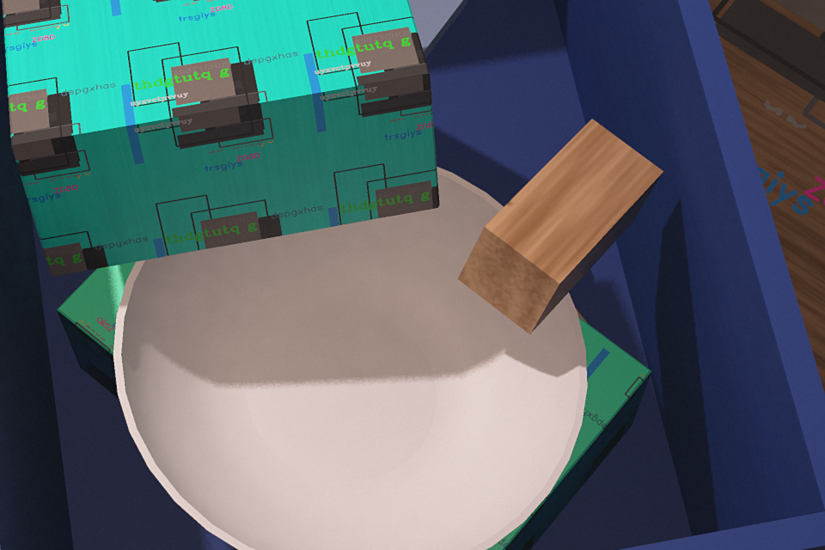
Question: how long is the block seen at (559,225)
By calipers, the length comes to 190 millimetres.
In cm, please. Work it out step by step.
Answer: Real size = 19.0 cm (as stated)
No estimate is needed, so the answer is 19.0 cm.
